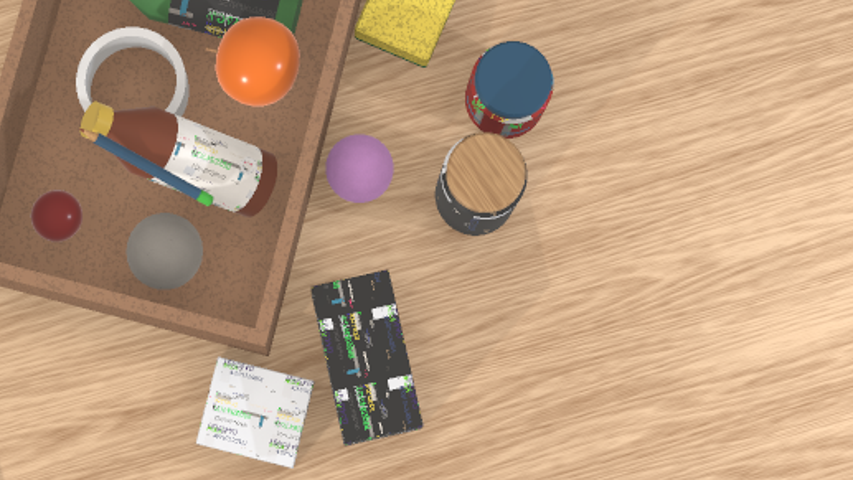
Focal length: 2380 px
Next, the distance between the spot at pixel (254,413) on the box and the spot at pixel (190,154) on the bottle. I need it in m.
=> About 0.22 metres
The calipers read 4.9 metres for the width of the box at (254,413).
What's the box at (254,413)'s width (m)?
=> About 0.08 metres, going by the photo. Is 4.9 metres a typo?
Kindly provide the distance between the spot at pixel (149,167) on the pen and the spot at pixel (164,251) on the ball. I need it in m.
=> About 0.08 metres
